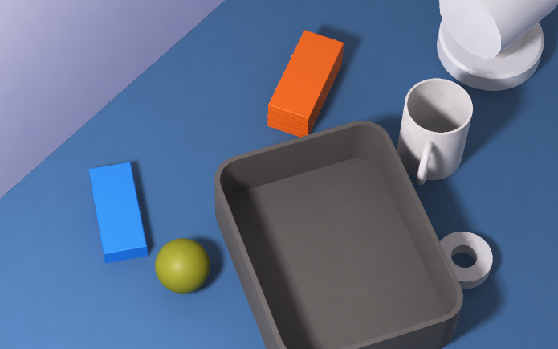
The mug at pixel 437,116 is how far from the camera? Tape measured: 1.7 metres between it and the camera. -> 1.7 metres
